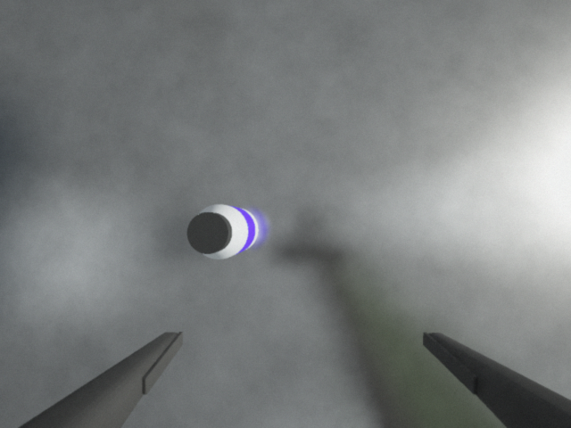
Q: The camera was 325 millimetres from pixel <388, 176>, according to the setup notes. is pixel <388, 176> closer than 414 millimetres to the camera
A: yes
